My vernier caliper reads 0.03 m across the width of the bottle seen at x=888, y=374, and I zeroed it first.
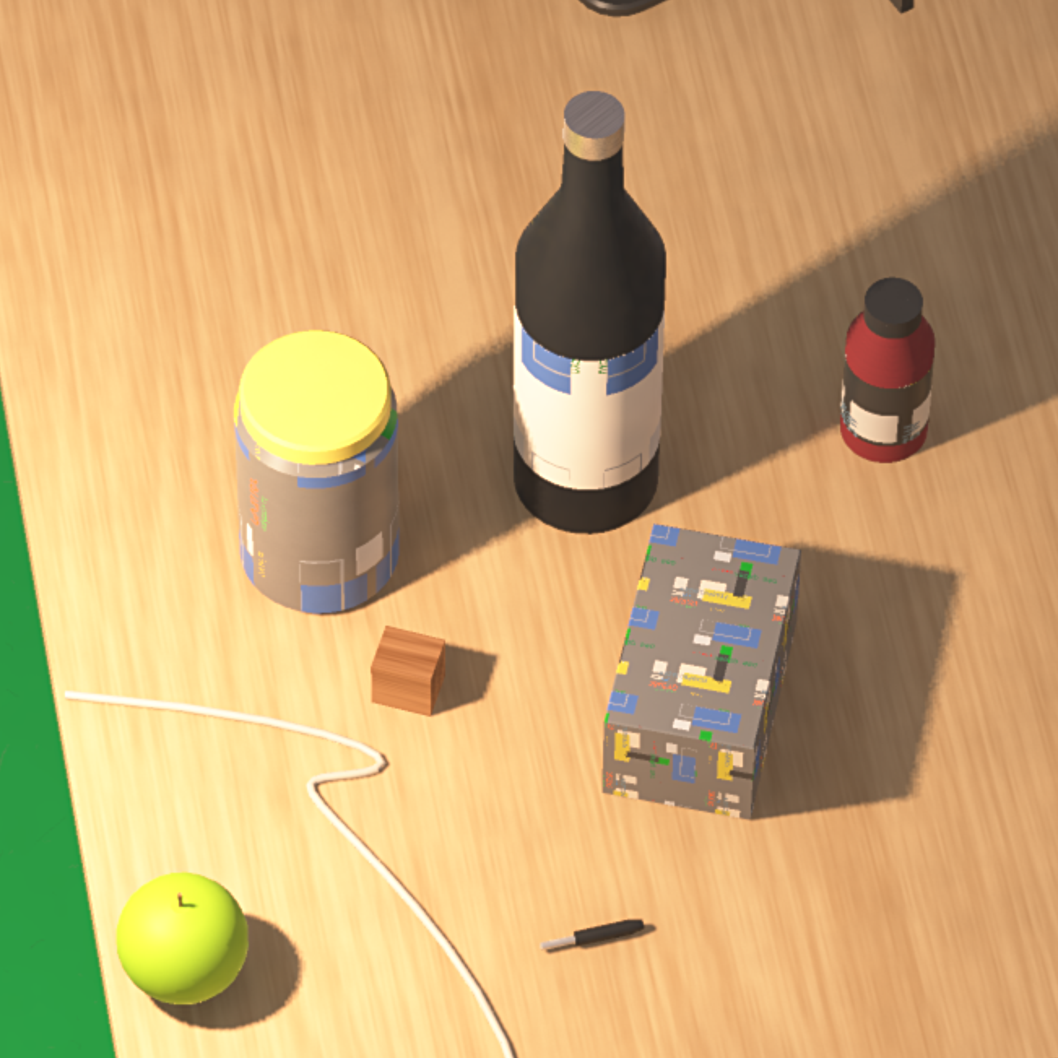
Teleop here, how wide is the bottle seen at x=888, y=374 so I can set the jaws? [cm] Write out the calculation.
Actual size = 3.0 cm (as stated)
Answer: 3.0 cm
